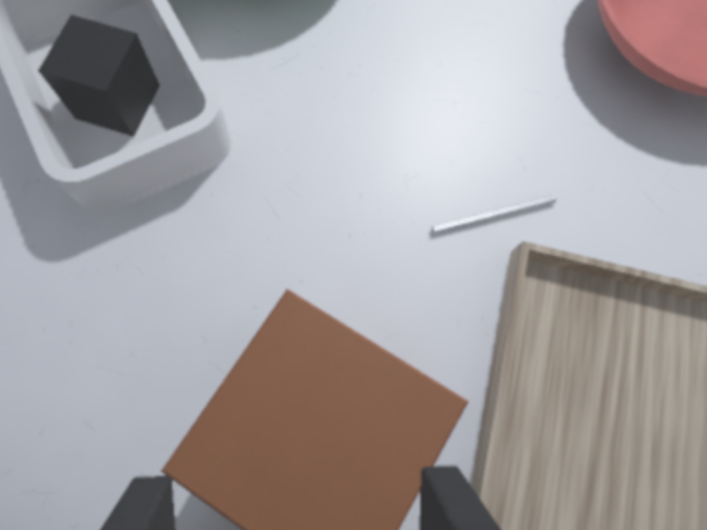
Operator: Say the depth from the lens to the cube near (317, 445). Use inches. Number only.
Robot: 4.7
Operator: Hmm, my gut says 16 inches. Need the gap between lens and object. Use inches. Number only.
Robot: 4.7
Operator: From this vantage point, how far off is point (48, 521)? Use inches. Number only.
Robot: 6.2
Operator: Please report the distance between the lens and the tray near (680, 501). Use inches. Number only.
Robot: 7
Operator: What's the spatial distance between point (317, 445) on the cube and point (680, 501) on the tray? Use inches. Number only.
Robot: 6
